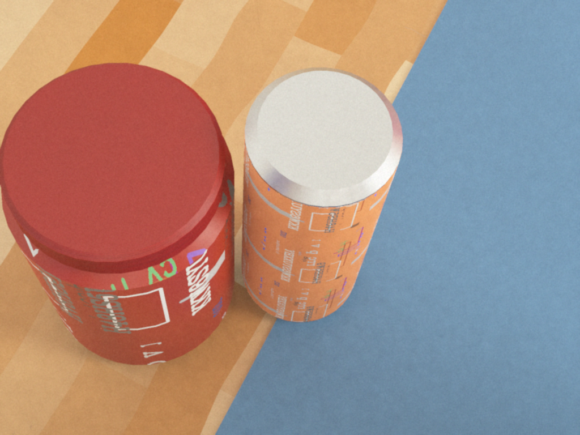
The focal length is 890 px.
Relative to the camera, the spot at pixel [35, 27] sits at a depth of 46.5 centimeters.
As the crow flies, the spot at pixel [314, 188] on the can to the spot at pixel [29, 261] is 10.5 centimeters.
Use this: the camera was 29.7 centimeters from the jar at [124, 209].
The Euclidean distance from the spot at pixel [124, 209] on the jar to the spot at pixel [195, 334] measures 10.5 centimeters.
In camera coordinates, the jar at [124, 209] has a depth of 29.7 centimeters.
